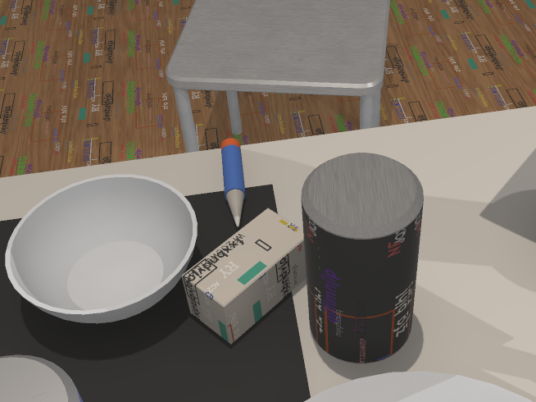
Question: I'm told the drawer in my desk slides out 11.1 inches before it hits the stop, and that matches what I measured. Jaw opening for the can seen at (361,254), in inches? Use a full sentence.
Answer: For the can seen at (361,254), the width is 2.5 inches.

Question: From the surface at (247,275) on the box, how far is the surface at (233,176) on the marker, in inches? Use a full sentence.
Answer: The segment joining the surface at (247,275) on the box and the surface at (233,176) on the marker has a length of 4.8 inches.

